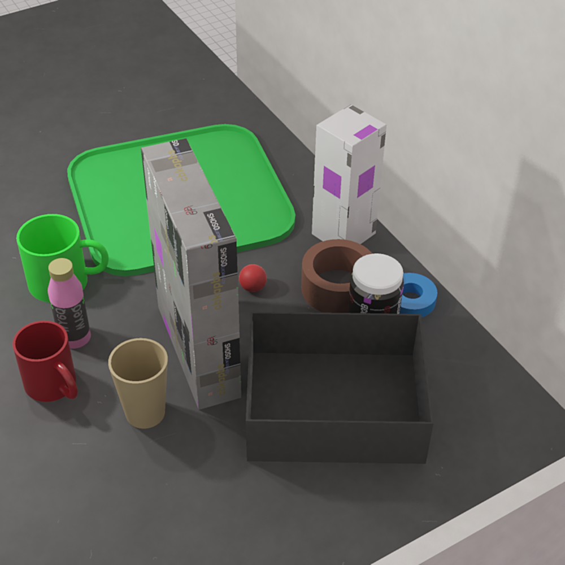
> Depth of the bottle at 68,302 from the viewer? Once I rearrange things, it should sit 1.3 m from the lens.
Along the camera's viewing axis, the bottle at 68,302 is 1.322 m out.
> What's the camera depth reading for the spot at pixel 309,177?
The spot at pixel 309,177 sits 1.648 m from the camera.
